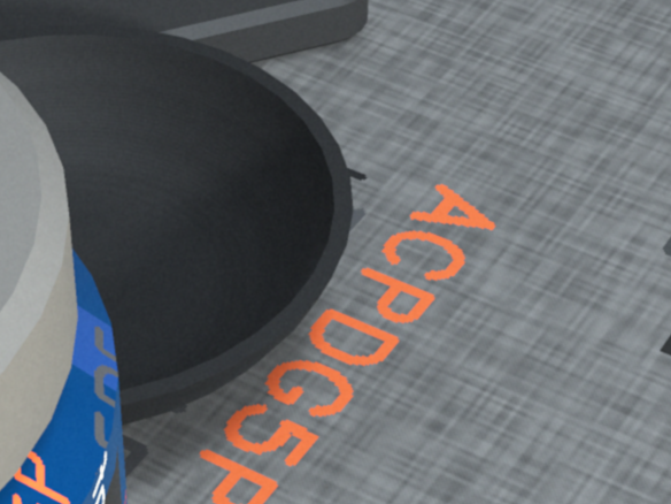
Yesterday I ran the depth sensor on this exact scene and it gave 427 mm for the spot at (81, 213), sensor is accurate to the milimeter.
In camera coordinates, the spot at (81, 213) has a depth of 427 mm.
